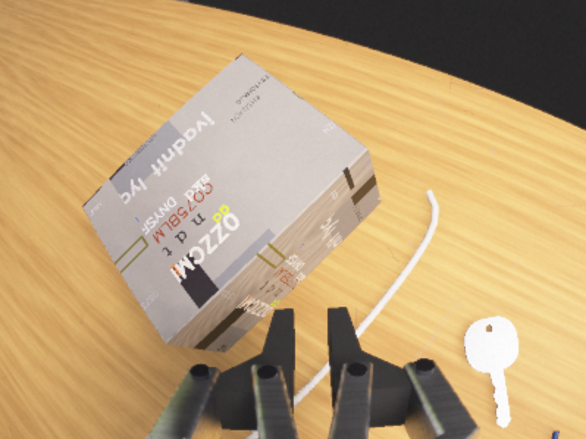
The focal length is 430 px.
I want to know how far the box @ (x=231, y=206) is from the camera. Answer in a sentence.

The box @ (x=231, y=206) has a depth from the camera of 0.185 metres.

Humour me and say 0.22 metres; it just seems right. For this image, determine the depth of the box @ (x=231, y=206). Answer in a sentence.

Along the camera's viewing axis, the box @ (x=231, y=206) is 0.185 metres out.

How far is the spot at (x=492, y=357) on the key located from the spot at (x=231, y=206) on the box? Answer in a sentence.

A straight line from the spot at (x=492, y=357) on the key to the spot at (x=231, y=206) on the box would be 0.143 metres long.

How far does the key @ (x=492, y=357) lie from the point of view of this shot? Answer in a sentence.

The distance between the lens and the key @ (x=492, y=357) is 0.186 metres.

